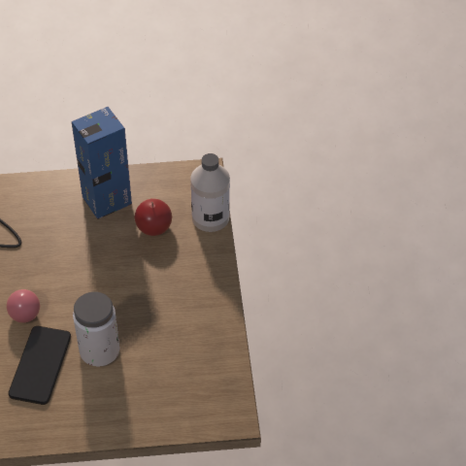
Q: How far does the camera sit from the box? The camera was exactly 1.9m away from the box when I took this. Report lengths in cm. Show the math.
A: Depth = 190.0 cm (from the question)
There's nothing to calculate: the depth is 190.0 cm.
